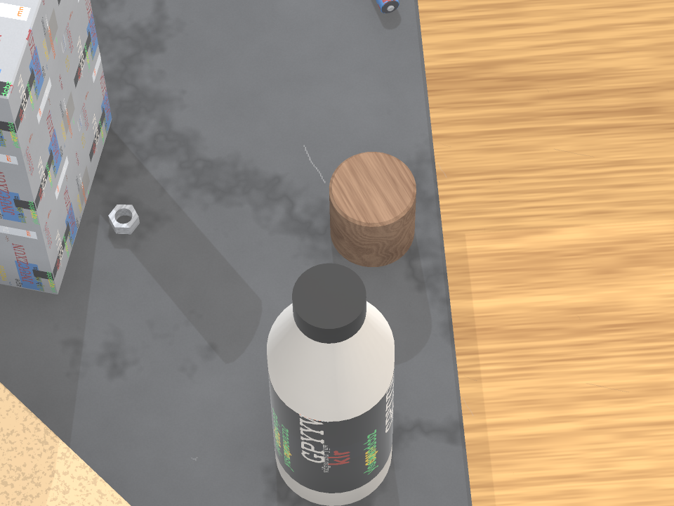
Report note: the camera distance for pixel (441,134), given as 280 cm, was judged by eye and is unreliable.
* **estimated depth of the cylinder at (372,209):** 106 cm
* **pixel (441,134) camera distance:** 207 cm
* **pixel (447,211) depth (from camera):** 203 cm
